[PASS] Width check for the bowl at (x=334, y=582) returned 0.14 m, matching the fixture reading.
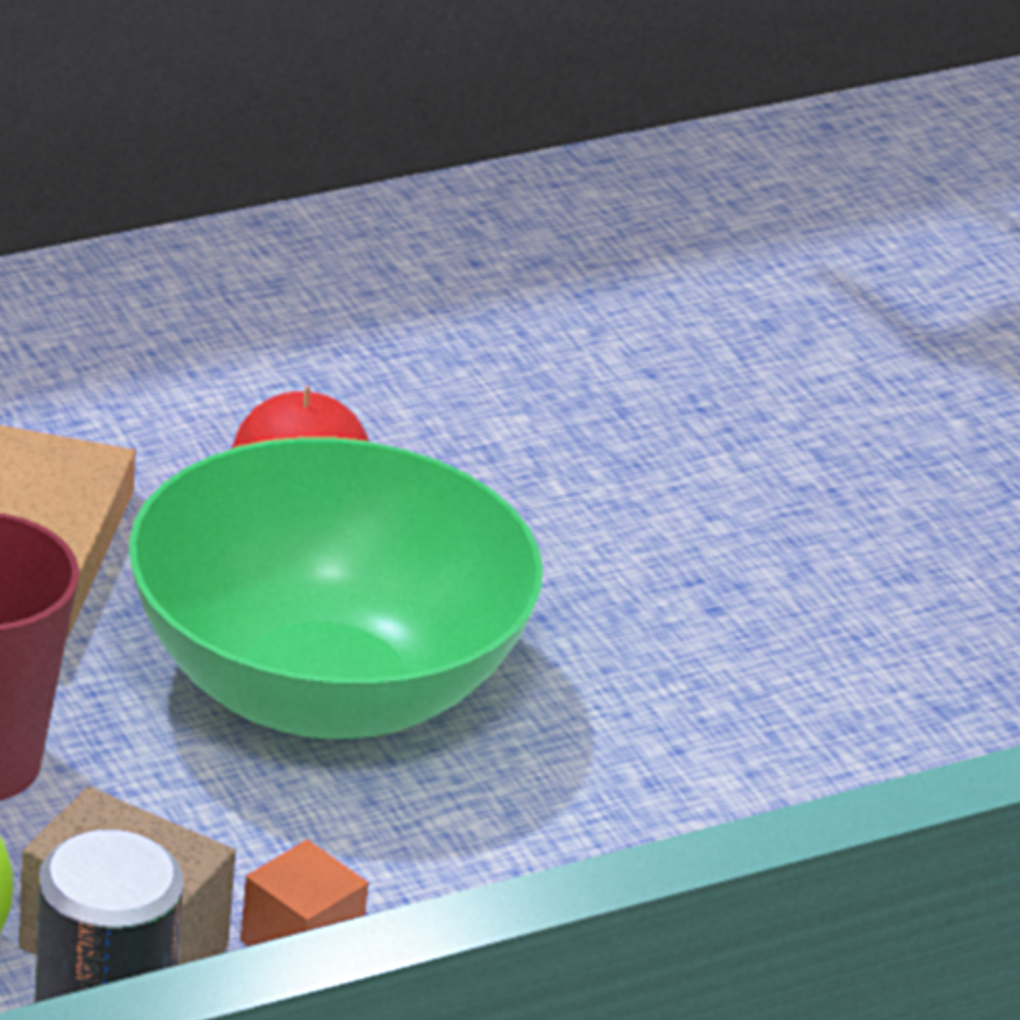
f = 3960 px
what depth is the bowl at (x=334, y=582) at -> That's 1.44 m.
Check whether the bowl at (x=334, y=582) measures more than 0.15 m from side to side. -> No.
